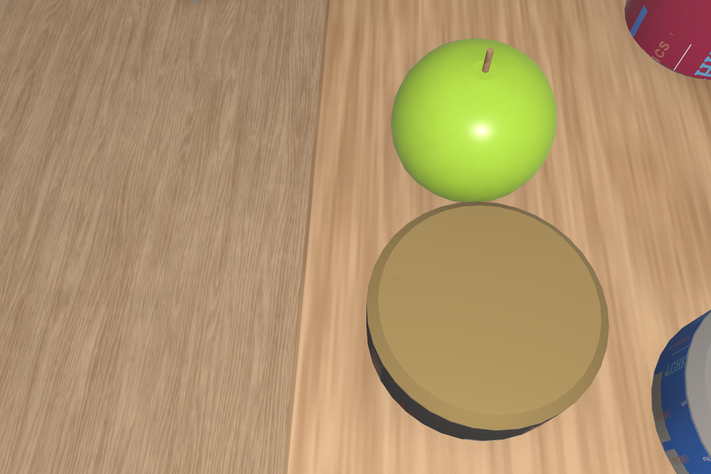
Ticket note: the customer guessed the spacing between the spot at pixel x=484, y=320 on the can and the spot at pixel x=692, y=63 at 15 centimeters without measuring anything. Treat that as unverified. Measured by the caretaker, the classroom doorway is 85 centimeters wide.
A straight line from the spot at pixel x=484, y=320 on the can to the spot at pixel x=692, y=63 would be 17.8 centimeters long.
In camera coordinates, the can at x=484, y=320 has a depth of 20.2 centimeters.
